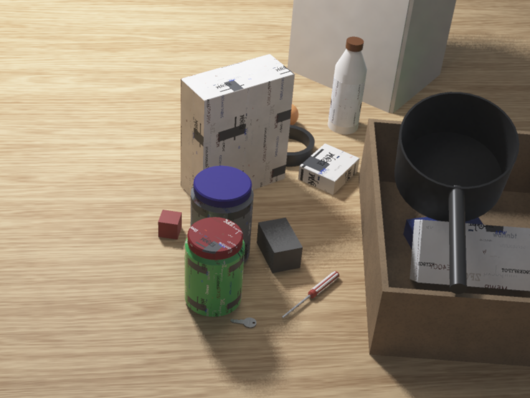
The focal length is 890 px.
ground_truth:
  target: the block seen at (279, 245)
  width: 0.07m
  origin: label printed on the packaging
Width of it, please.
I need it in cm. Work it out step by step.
Physical size: about 7.0 cm (your figure)
Answer: 7.0 cm
